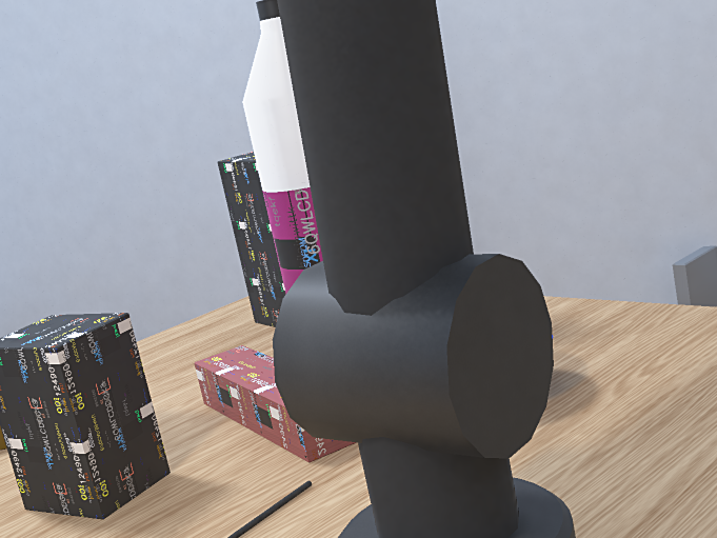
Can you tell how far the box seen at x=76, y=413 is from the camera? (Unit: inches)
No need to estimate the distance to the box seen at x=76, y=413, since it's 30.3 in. 30.3 in
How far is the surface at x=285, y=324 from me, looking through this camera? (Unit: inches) 22 in
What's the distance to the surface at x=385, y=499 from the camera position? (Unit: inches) 21.9 in
